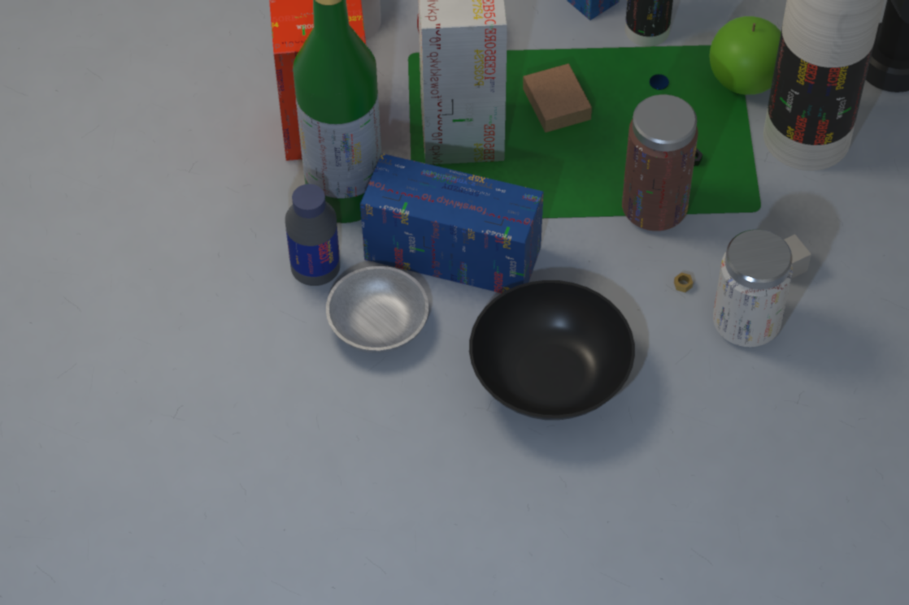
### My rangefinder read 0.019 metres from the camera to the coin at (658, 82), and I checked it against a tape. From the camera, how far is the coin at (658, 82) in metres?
That 0.019 metres doesn't fit this picture. I'd estimate 2.15 metres.

